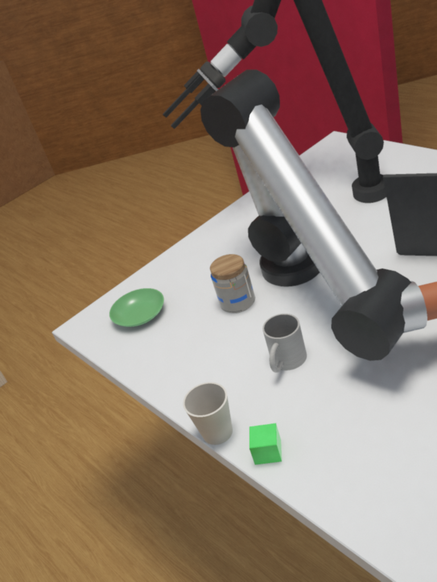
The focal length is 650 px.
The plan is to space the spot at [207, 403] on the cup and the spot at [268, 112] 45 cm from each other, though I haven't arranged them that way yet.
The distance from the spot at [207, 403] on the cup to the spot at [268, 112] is 54 cm.
